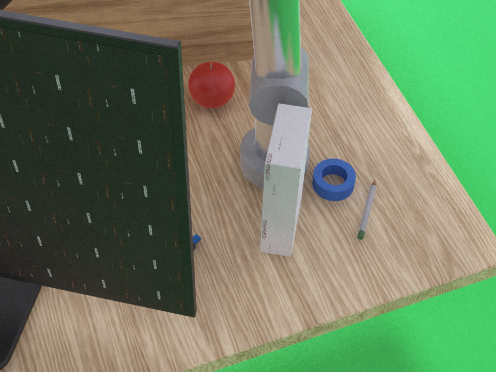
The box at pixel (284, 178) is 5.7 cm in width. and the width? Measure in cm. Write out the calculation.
True size = 5.7 cm (given)
No estimate is needed, so the answer is 5.7 cm.
